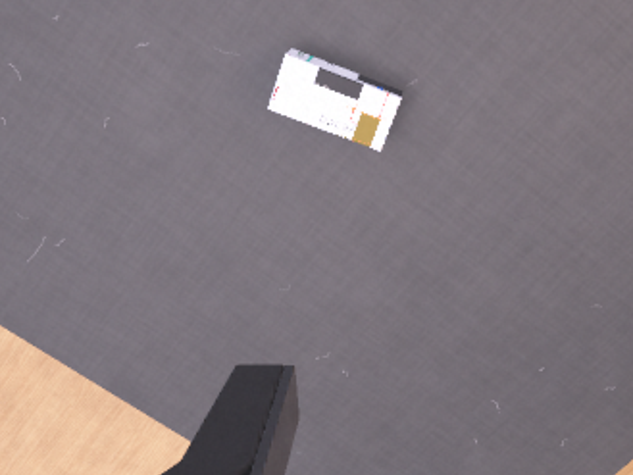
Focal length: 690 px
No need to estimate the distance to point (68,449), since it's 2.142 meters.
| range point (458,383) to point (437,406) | 0.032 meters |
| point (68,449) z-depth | 2.142 meters |
